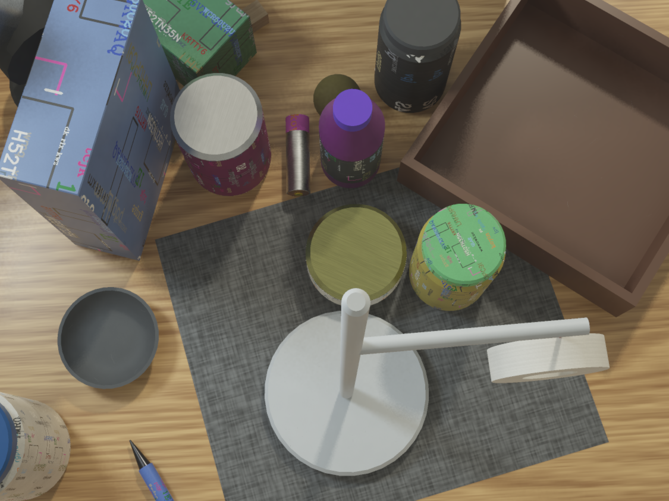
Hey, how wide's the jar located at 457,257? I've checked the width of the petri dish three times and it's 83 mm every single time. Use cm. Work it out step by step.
Distance from the camera ≈ 74.9 cm
Endpoints: (422, 229), (489, 283)
Apparent span = sqrt((489 - 422)^2 + (283 - 229)^2) = 86 px
Focal length ≈ 990 px
True span = distance from the camera * apparent span / focal length = 74.9 * 86 / 990 = 6.5 cm
